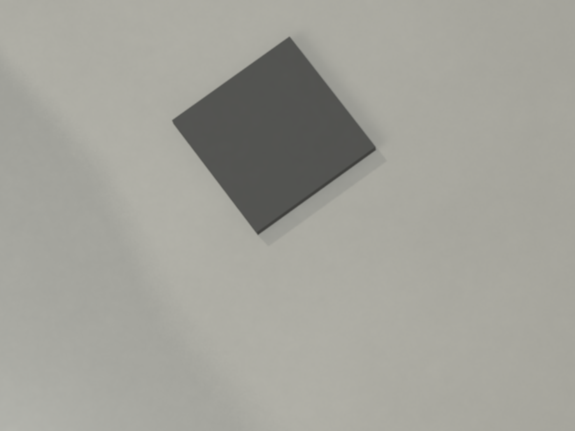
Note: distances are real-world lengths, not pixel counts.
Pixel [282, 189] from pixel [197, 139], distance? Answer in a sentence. Between pixel [282, 189] and pixel [197, 139], the distance is 3.2 centimeters.
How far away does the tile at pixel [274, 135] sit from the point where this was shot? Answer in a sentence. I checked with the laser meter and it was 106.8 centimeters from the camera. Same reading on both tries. The distance between the lens and the tile at pixel [274, 135] is 106.8 centimeters.
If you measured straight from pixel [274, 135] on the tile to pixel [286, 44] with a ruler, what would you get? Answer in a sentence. The 3D distance between pixel [274, 135] on the tile and pixel [286, 44] comes to 3.2 centimeters.
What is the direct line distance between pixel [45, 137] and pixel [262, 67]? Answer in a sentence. The straight-line distance between pixel [45, 137] and pixel [262, 67] is 7.7 centimeters.
